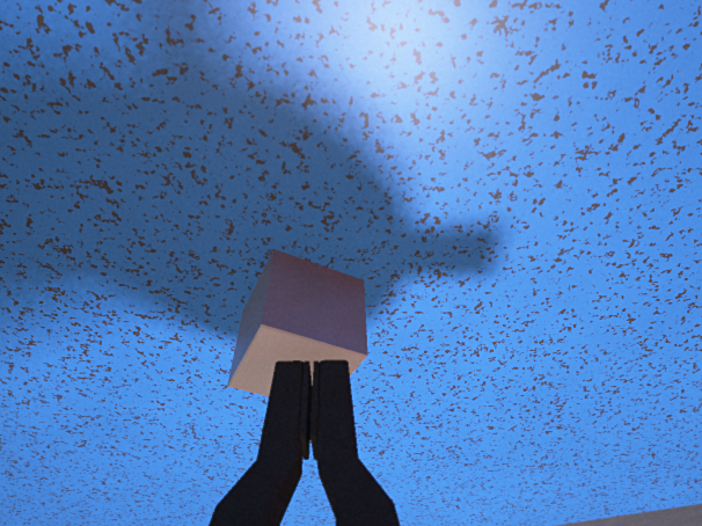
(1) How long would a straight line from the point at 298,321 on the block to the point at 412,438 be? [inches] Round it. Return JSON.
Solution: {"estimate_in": 5}
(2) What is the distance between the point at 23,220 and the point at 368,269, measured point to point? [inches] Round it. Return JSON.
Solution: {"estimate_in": 4}
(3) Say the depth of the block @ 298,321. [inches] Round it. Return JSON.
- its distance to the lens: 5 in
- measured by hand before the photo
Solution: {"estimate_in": 5}
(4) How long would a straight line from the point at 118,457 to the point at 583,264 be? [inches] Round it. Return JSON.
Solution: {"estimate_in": 9}
